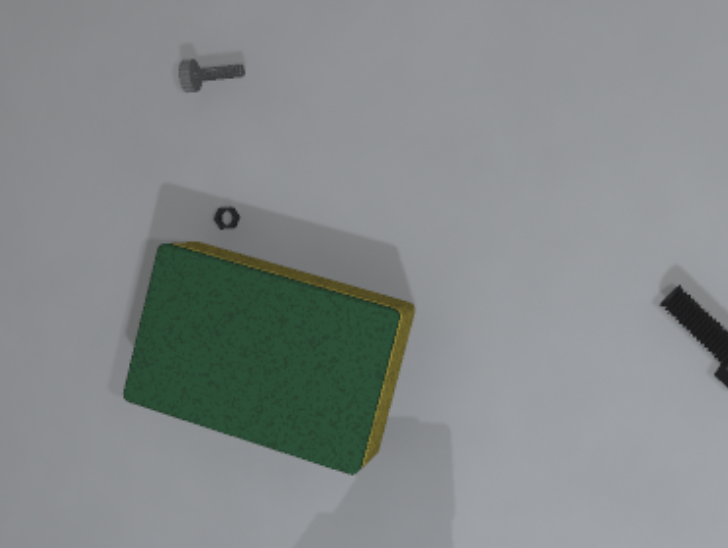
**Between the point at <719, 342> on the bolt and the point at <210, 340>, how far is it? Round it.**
The direct distance between the point at <719, 342> on the bolt and the point at <210, 340> works out to 20 cm.

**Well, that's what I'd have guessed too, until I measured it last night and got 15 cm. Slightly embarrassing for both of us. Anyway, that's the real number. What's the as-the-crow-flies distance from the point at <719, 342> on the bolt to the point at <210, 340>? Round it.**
Between the point at <719, 342> on the bolt and the point at <210, 340>, the distance is 15 cm.

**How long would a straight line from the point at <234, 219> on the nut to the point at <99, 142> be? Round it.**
The direct distance between the point at <234, 219> on the nut and the point at <99, 142> works out to 6 cm.

